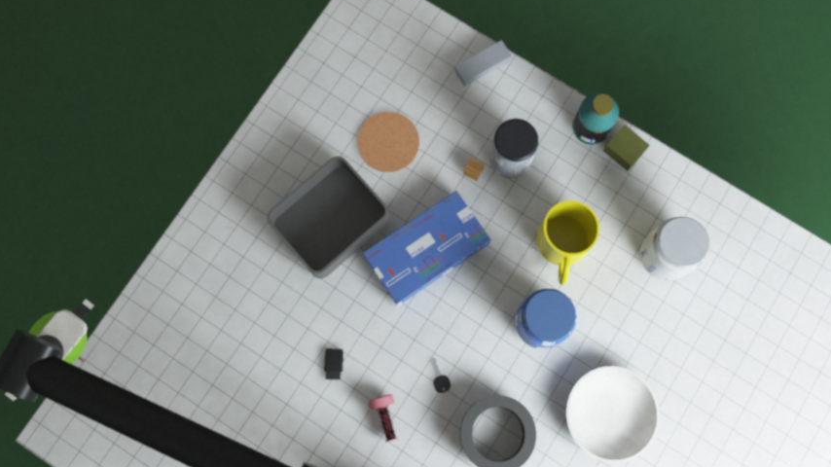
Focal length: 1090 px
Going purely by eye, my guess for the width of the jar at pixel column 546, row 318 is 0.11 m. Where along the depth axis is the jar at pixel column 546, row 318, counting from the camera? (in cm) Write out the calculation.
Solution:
True span ≈ 7.8 cm
Opposite edges: (524, 301), (567, 337)
Span in the image = sqrt((567 - 524)^2 + (337 - 301)^2) = 56 px
Distance from the camera = focal length * true span / span in the image = 1090 * 7.8 / 56 = 151.8 cm
